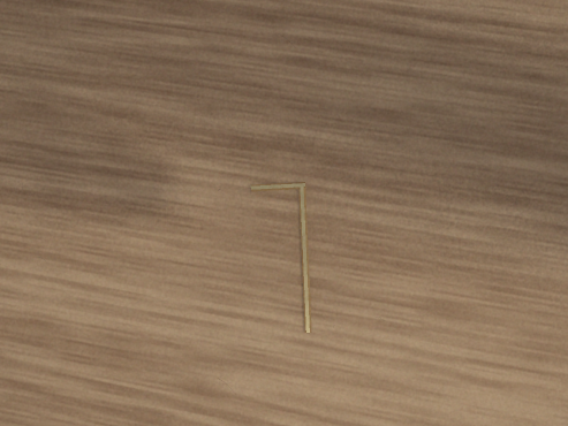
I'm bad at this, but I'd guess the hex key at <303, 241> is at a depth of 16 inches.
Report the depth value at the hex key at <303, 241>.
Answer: Approx. 14.5 inches.
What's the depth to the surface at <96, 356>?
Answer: Approx. 15 inches.
